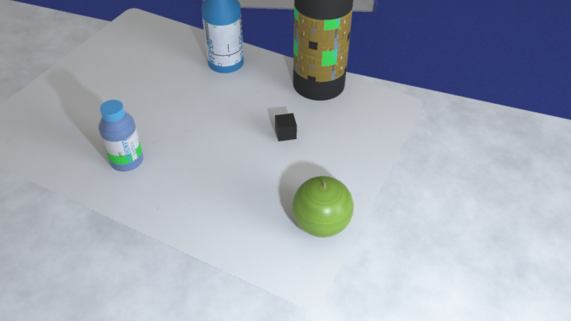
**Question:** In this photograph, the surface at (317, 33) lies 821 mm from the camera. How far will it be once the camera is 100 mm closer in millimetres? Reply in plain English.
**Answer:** That comes to 721 mm.

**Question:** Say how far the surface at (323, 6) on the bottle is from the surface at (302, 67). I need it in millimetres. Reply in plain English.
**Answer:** Straight line: 122 mm.

